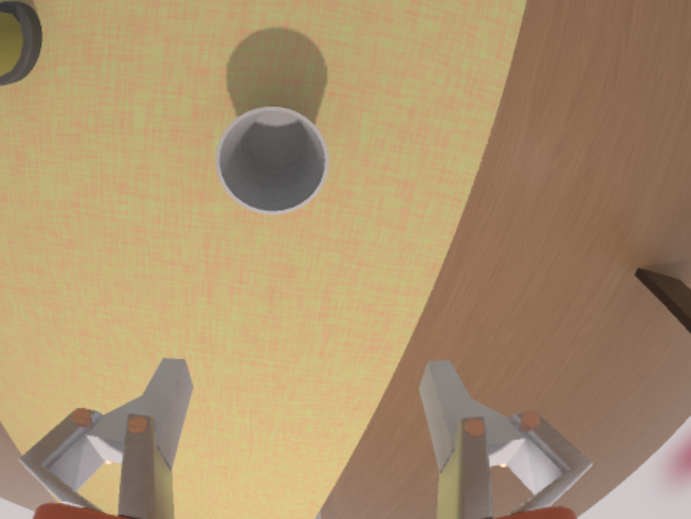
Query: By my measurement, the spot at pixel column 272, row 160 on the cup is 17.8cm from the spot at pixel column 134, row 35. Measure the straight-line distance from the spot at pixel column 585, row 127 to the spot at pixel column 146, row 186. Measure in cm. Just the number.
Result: 137
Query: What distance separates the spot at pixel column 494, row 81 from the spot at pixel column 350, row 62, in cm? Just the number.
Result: 14
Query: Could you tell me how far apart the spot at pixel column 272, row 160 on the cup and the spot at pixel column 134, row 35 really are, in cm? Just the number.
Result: 17.8
